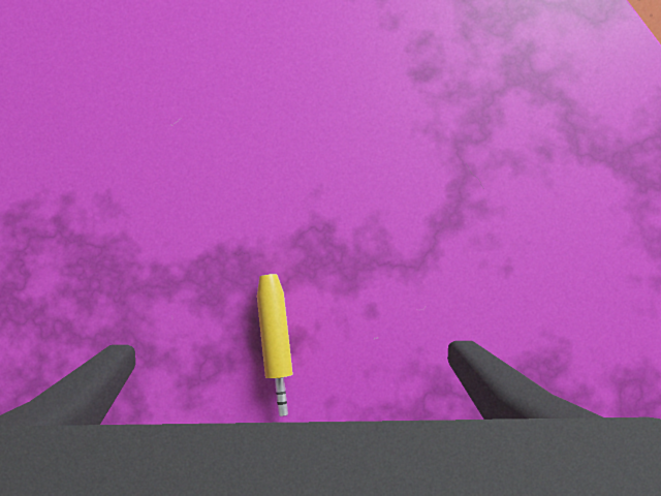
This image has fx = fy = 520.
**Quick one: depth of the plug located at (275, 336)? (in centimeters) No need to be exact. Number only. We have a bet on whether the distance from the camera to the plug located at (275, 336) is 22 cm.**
18

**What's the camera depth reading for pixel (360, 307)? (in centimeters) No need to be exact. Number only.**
19

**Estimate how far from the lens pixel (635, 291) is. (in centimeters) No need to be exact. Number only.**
19

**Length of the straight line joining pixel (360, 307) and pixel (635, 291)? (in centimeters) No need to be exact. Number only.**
10

